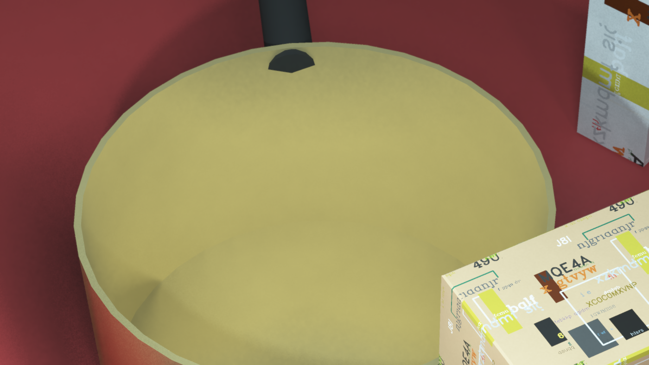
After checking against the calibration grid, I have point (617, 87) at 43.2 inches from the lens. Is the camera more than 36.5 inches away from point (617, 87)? Yes.
